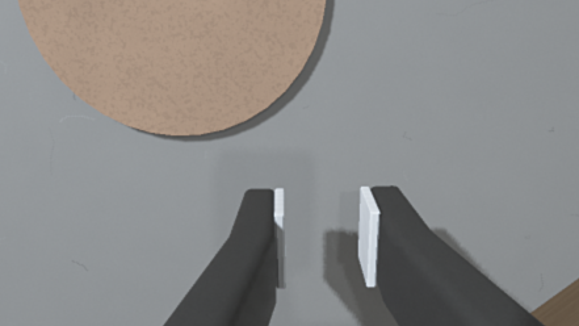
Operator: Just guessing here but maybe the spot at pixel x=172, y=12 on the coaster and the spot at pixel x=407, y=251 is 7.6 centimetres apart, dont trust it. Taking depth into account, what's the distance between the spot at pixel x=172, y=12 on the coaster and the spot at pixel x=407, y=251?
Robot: 9.8 centimetres
